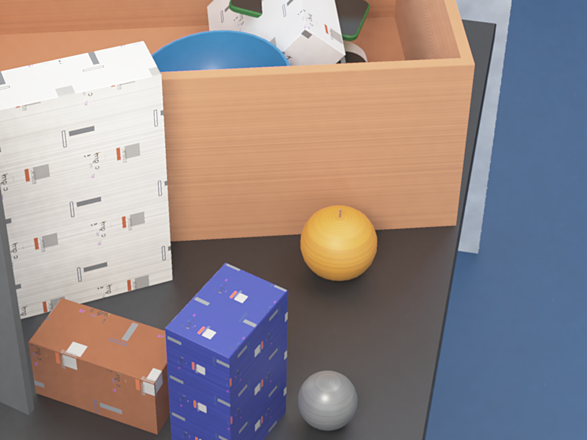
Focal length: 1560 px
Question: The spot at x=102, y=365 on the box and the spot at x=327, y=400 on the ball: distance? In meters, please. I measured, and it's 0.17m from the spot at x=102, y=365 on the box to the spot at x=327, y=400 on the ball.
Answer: 0.17m

